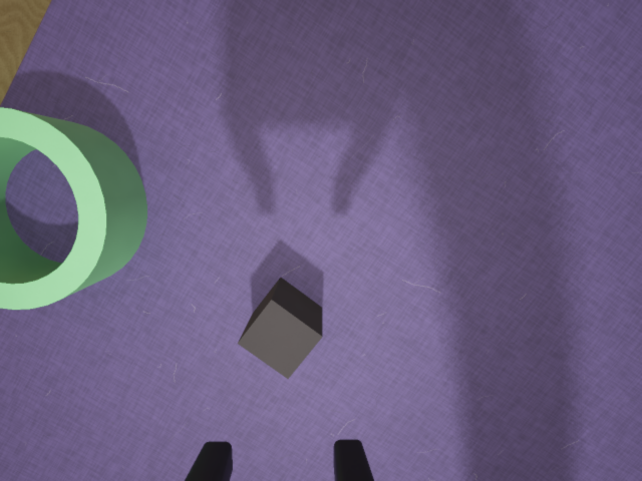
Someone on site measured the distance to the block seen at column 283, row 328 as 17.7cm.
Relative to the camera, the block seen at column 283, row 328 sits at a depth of 17.7cm.
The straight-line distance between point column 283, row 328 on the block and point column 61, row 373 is 14.6cm.
